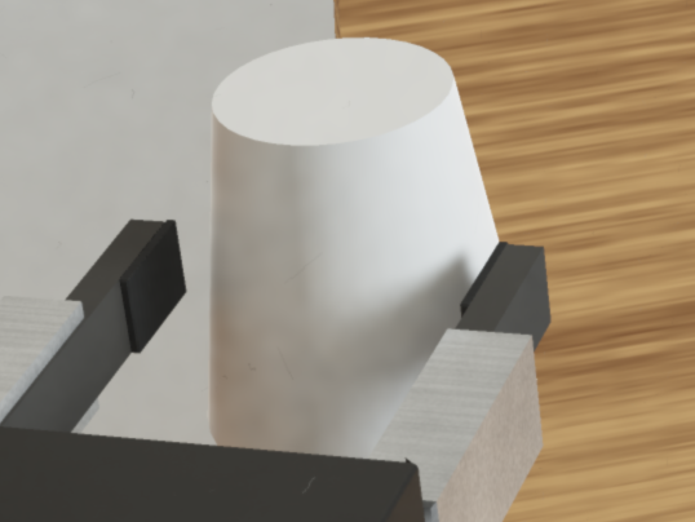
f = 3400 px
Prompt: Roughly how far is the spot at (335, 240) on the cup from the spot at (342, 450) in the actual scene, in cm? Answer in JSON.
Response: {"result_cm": 5}

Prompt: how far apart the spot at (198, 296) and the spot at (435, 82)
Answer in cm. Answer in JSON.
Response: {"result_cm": 157.4}

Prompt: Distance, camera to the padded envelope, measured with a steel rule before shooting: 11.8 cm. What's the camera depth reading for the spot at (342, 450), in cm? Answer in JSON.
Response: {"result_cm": 76.5}

